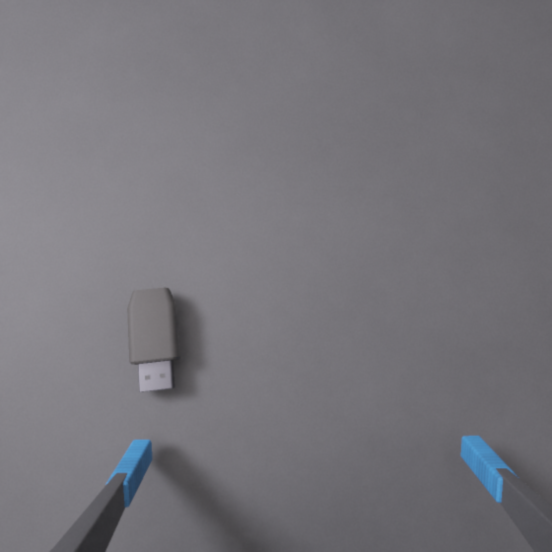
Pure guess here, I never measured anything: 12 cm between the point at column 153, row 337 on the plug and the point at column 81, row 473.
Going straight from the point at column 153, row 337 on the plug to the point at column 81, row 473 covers 4.9 cm.
